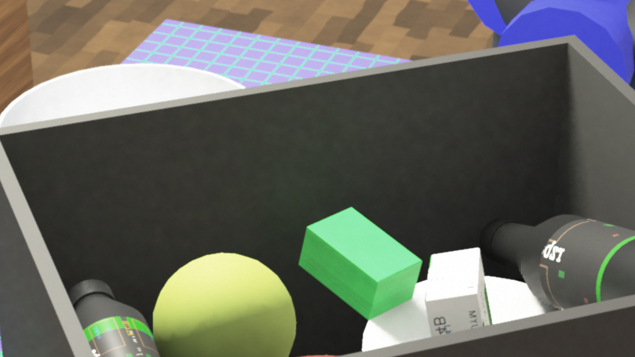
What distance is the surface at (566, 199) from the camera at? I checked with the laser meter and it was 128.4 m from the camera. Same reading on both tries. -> 128.4 m can't be right. It looks like about 128.4cm.
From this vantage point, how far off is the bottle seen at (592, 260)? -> Estimated at 109.8cm.
